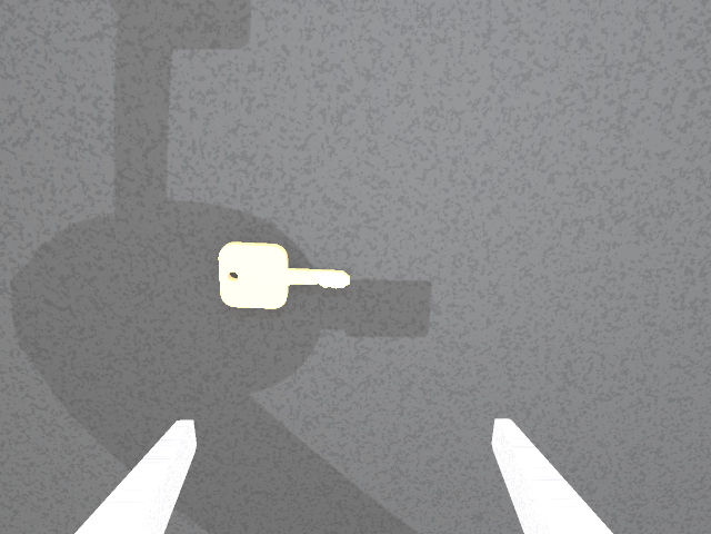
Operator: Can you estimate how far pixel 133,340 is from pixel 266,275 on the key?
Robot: 7 centimeters
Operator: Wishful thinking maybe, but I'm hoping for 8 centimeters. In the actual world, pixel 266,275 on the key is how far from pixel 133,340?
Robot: 7 centimeters
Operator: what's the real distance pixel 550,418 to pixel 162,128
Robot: 20 centimeters
